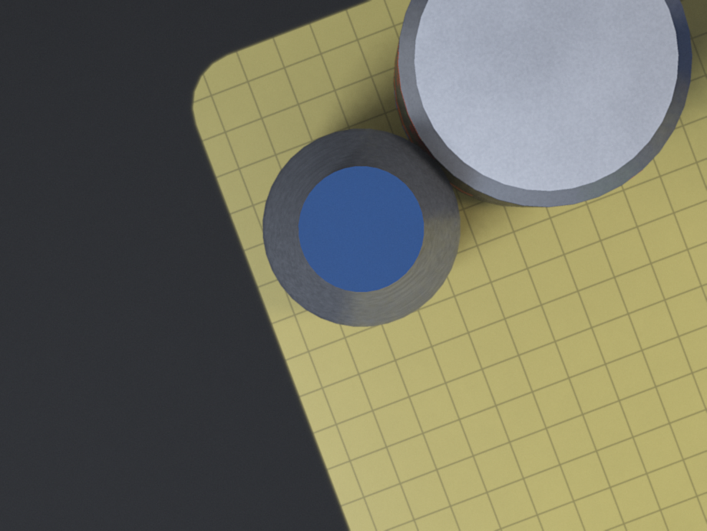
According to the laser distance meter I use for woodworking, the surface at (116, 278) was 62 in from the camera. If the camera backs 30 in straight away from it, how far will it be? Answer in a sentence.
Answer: That would be 92 in.
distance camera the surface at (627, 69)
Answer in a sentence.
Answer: The camera sees the surface at (627, 69) at a depth of 25.3 in.
